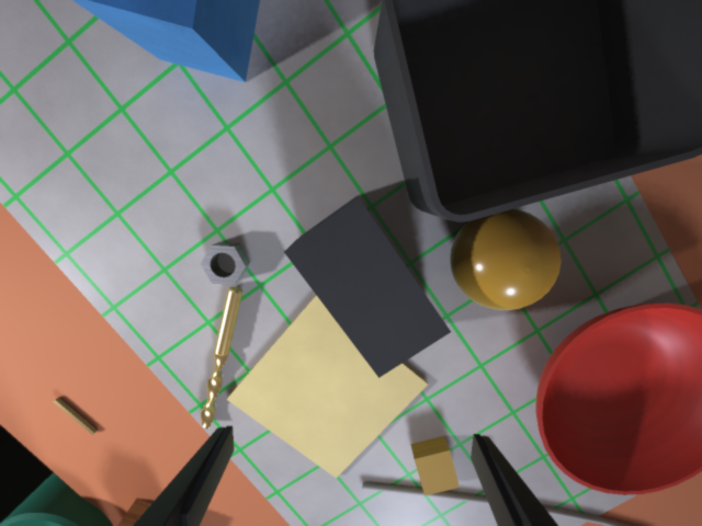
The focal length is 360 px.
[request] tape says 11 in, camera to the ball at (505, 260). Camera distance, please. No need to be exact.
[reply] 11 in
